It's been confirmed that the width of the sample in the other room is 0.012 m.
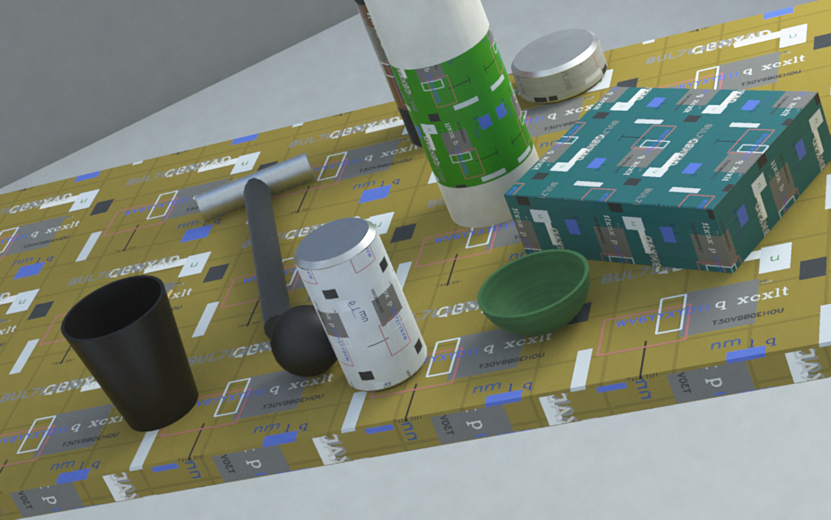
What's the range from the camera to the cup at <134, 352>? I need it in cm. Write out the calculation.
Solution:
Physical size ≈ 7.6 cm
Opposite edges: (98, 382), (177, 325)
Size in the image = sqrt((177 - 98)^2 + (382 - 325)^2) = 97 px
Focal length ≈ 2070 px
Depth = focal length * physical size / size in the image = 2070 * 7.6 / 97 = 162.2 cm
